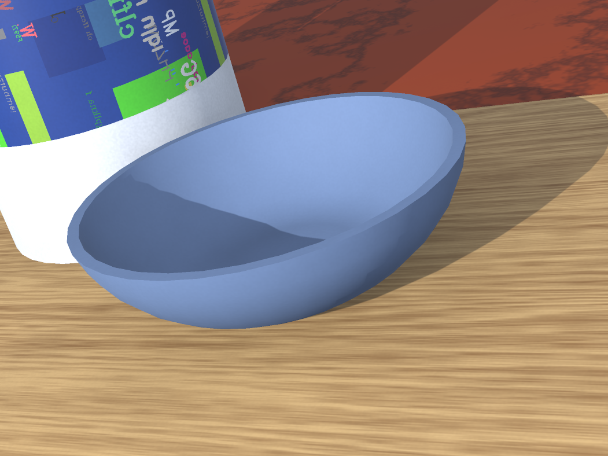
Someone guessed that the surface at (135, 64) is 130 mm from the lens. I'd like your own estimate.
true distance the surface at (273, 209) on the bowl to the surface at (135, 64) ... 57 mm
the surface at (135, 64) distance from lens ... 260 mm
